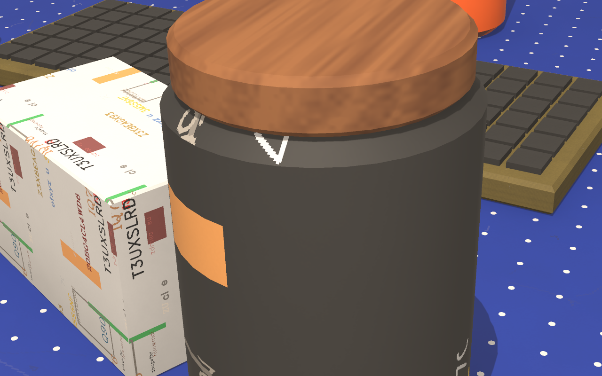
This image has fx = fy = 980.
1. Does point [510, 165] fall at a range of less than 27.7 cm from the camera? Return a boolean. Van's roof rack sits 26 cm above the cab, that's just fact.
false
